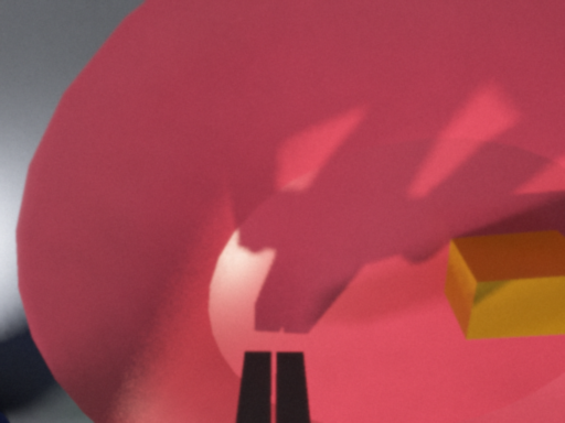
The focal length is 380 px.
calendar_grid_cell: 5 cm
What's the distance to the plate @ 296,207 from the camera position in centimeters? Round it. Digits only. 9
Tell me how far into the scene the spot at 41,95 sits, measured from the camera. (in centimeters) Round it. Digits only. 8
